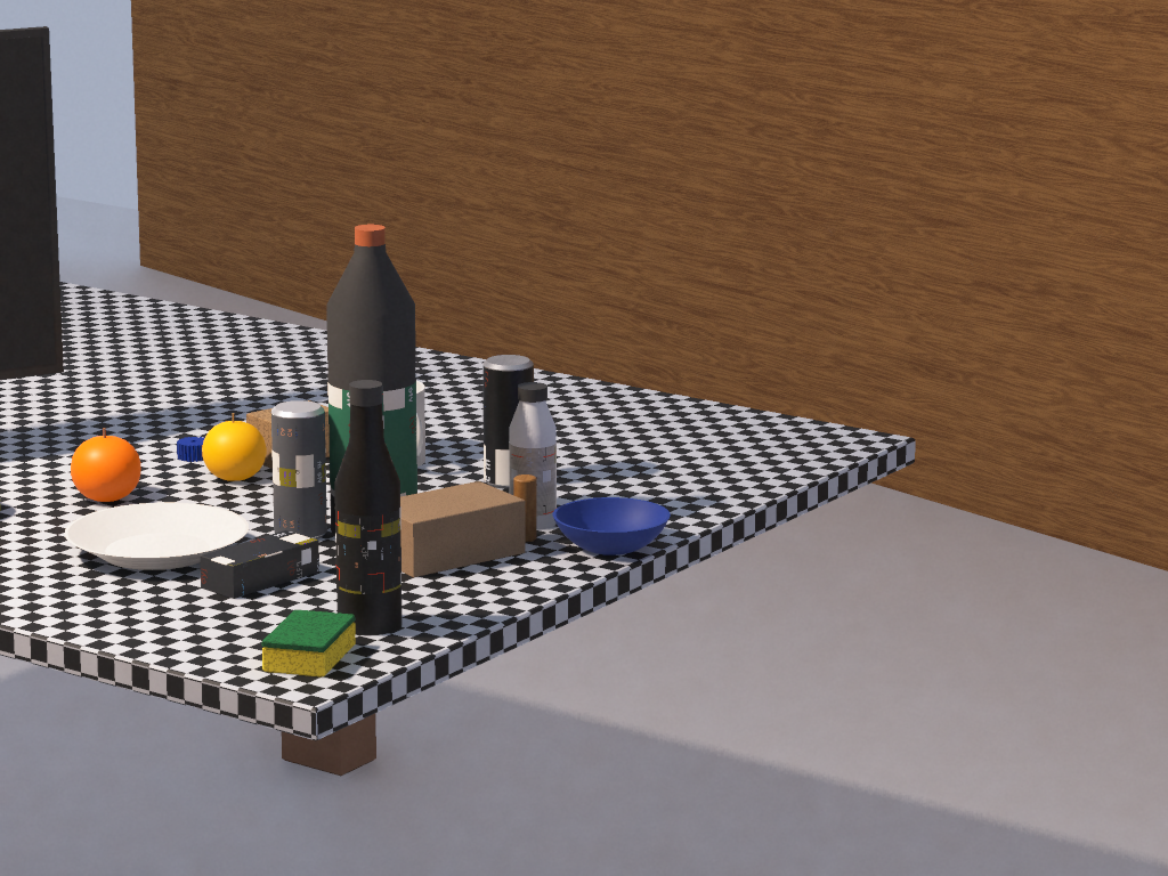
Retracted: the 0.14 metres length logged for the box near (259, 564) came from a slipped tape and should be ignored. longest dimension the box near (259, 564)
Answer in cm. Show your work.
Distance from the camera ≈ 320.5 cm
Opposite edges: (201, 582), (319, 546)
Span in the image = √((319 - 201)² + (582 - 546)²) = 123 px
Focal length ≈ 3340 px
Physical span = distance from the camera · span in the image / focal length = 320.5 · 123 / 3340 = 11.8 cm
